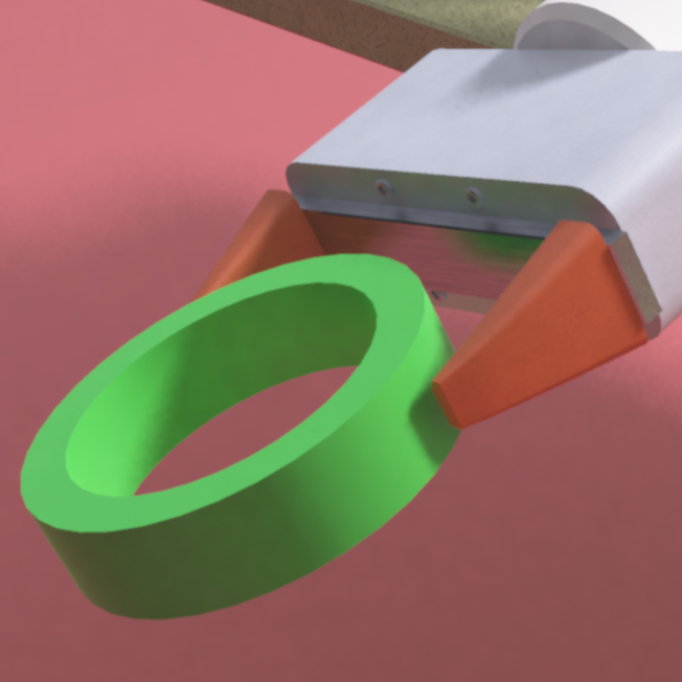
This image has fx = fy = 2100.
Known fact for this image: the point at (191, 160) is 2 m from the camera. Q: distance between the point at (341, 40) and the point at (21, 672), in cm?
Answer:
62.7 centimeters
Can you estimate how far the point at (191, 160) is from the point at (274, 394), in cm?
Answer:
45.8 centimeters
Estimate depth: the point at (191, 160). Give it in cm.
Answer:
200 centimeters
